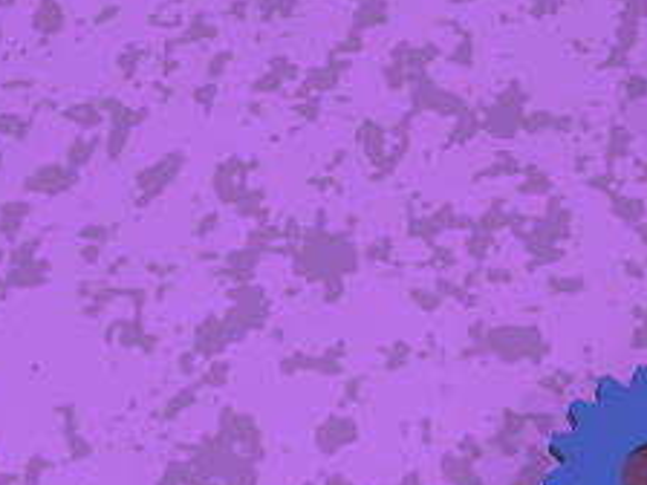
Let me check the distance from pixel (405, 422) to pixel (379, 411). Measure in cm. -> 0.5 centimeters
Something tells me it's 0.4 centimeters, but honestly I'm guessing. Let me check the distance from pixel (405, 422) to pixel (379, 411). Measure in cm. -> 0.5 centimeters
